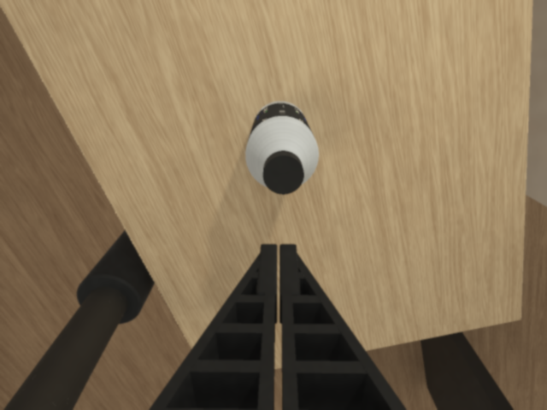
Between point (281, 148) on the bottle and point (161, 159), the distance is 20 cm.
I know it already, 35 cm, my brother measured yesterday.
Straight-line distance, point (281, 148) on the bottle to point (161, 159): 35 cm.
